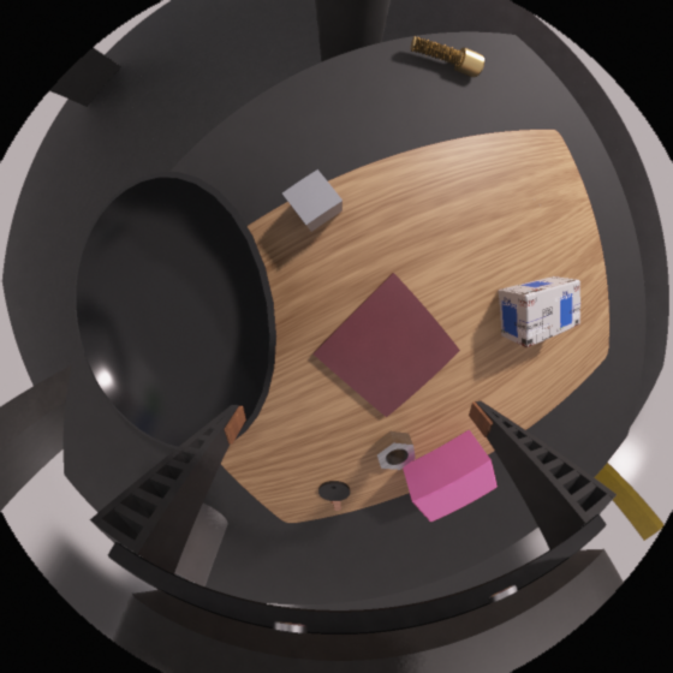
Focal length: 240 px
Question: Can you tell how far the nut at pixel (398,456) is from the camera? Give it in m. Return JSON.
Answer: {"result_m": 0.156}

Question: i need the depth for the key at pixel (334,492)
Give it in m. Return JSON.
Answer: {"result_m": 0.17}

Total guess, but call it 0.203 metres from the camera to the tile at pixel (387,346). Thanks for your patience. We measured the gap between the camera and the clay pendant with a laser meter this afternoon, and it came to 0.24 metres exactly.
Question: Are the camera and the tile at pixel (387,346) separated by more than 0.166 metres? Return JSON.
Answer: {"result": false}

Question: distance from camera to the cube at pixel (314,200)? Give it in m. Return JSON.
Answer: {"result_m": 0.097}

